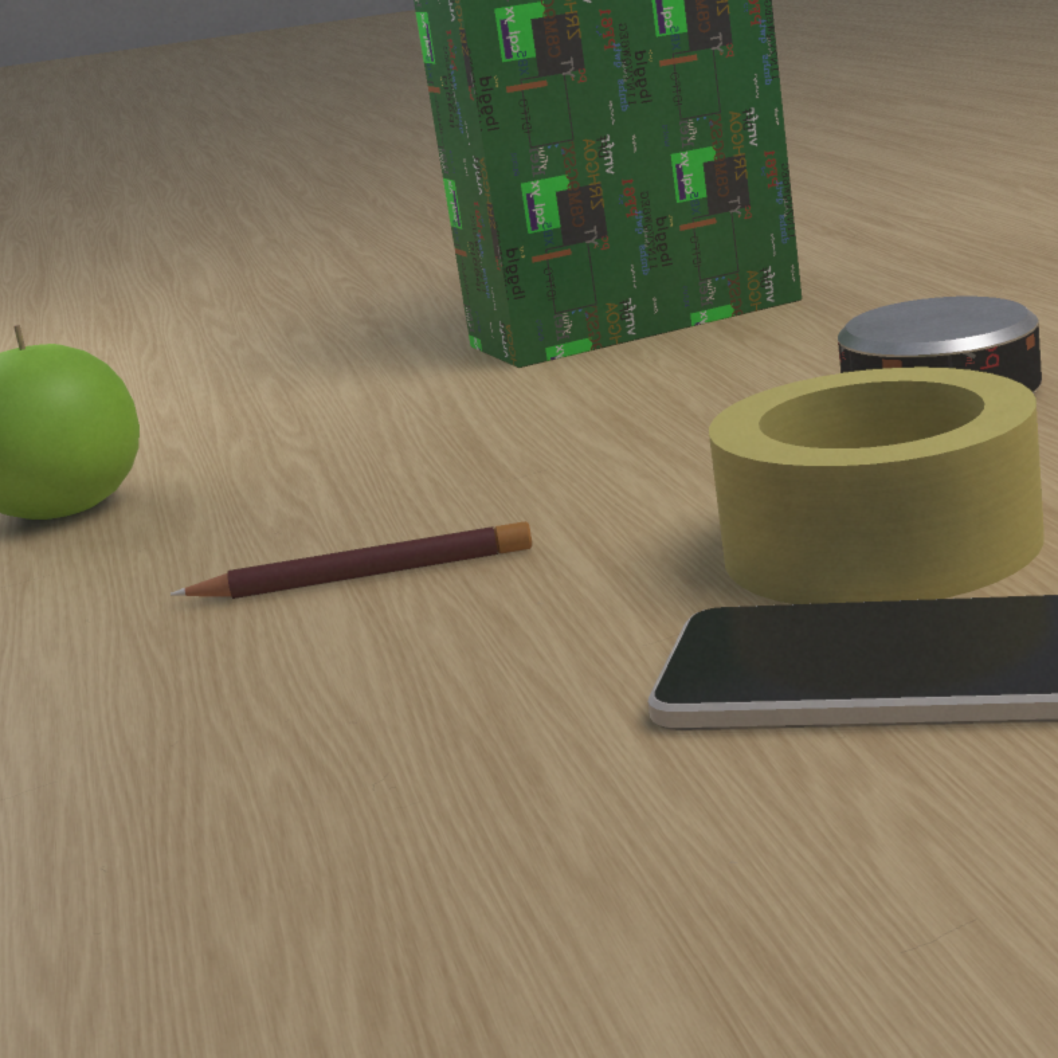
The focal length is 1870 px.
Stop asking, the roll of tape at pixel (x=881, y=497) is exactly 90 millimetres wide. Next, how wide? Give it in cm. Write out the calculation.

Actual size: about 9.0 cm (as stated)
So the width is 9.0 cm.
